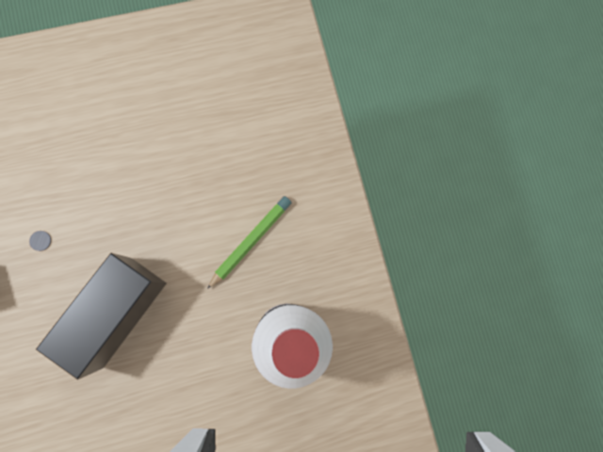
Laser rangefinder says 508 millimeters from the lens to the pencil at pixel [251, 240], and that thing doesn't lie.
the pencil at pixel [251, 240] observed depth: 508 millimeters
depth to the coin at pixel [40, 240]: 503 millimeters
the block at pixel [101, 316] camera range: 431 millimeters
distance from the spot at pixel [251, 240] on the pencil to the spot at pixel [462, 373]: 1221 millimeters
